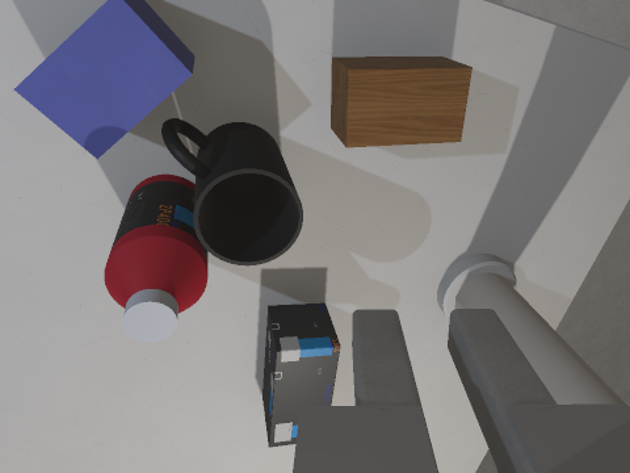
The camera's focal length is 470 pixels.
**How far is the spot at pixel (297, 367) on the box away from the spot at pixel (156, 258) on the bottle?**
About 195 millimetres

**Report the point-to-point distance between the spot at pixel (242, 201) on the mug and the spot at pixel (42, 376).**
About 266 millimetres

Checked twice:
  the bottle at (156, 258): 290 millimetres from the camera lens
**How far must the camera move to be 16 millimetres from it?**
274 millimetres

